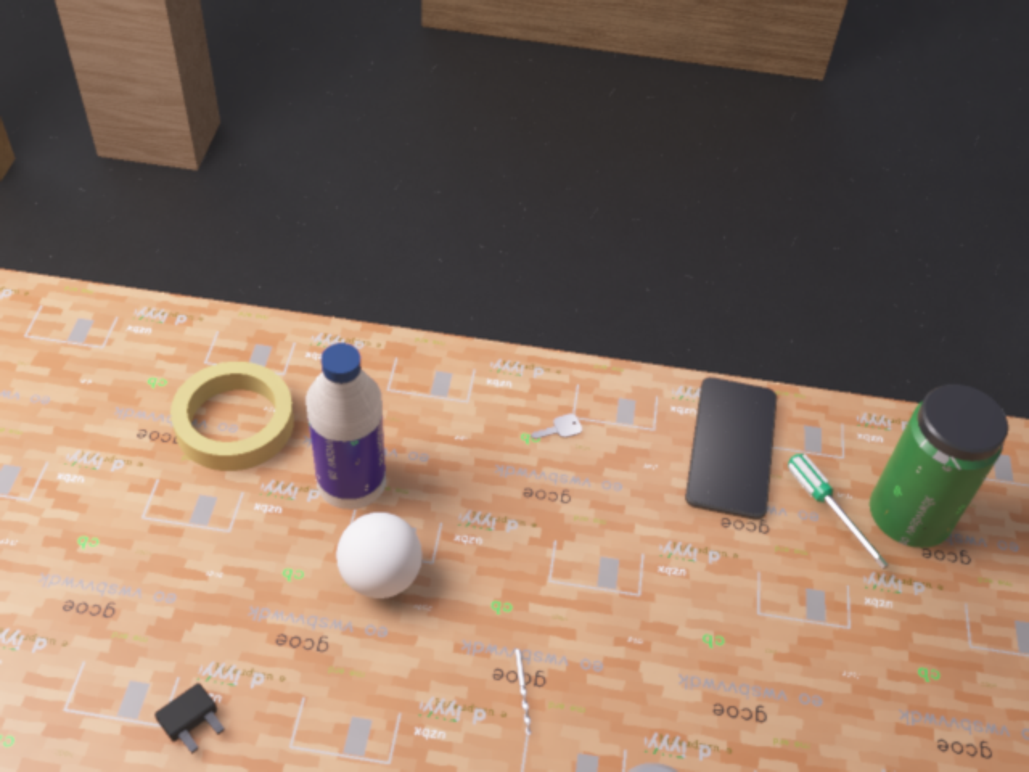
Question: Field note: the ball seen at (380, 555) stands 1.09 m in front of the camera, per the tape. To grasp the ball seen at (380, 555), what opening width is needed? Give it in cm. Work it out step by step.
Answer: Distance from the camera ≈ 109.0 cm (as stated)
Edges: (338, 555), (420, 555)
Size in pixels = 420 - 338 = 82 px
Focal length ≈ 1200 px
Physical size = distance from the camera * size in pixels / focal length = 109.0 * 82 / 1200 = 7.4 cm
